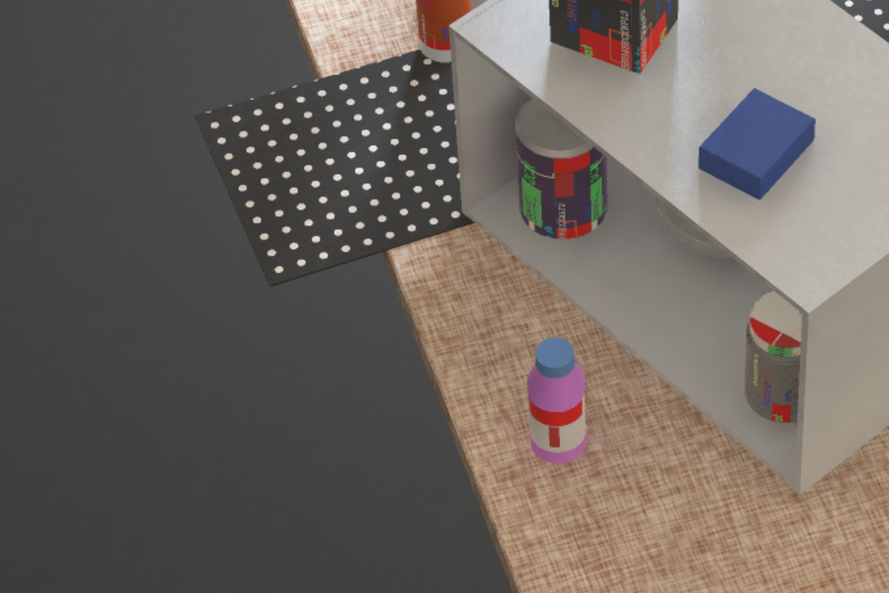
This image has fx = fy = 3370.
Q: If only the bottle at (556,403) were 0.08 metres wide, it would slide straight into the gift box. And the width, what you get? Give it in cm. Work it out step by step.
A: Distance: about 261.2 cm
Edges: (529, 401), (585, 399)
Apparent span = sqrt((585 - 529)^2 + (401 - 399)^2) = 56 px
True span = distance * apparent span / focal length = 261.2 * 56 / 3370 = 4.3 cm
